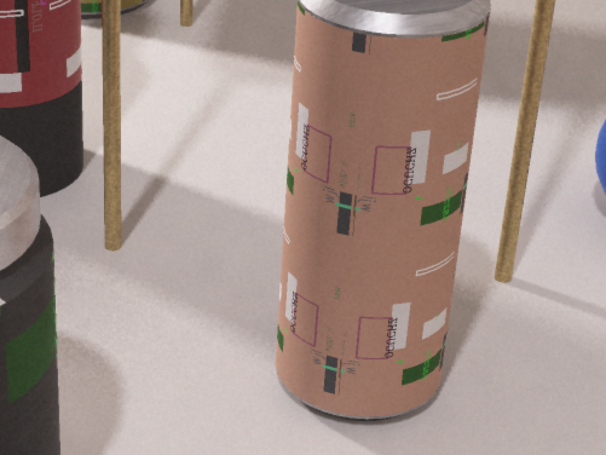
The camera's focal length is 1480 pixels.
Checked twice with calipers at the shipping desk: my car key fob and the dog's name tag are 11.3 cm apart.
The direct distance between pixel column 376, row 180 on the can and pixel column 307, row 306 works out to 5.1 cm.
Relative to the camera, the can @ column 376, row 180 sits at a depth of 41.1 cm.
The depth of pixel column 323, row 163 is 41.5 cm.
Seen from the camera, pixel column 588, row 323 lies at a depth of 51.3 cm.
